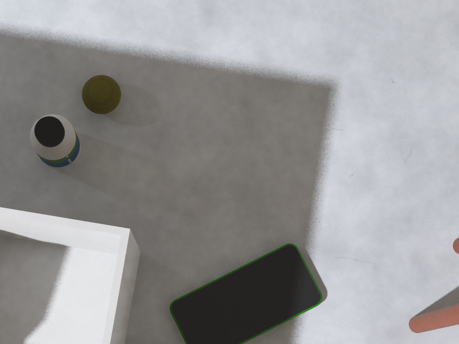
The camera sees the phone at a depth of 1.41 m.
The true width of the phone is 0.07 m.
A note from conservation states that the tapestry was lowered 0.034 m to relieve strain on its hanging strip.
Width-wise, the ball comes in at 0.04 m.
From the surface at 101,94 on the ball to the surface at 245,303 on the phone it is 0.27 m.
